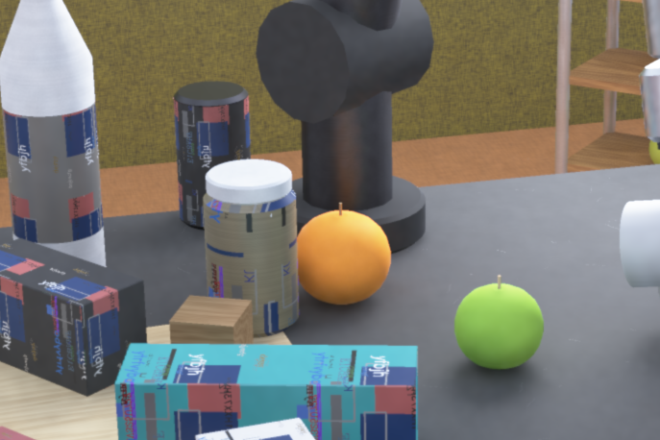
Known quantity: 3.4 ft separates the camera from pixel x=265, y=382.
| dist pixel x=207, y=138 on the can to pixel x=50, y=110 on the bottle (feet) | 0.5 |
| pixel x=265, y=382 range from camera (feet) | 3.4 |
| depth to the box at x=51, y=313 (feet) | 3.8 |
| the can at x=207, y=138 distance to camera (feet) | 4.5 |
